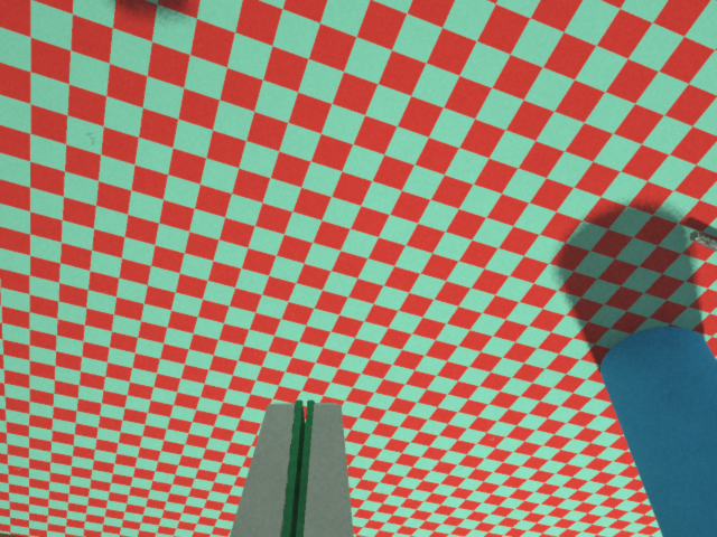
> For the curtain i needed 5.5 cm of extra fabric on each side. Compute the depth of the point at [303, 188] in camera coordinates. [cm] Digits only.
16
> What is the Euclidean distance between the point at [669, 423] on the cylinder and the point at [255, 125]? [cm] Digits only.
14.4
